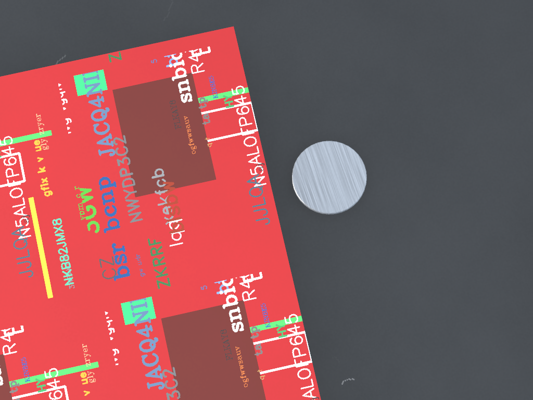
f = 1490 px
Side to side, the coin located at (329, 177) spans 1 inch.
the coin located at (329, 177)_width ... 1 inch
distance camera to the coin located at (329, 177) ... 20.1 inches
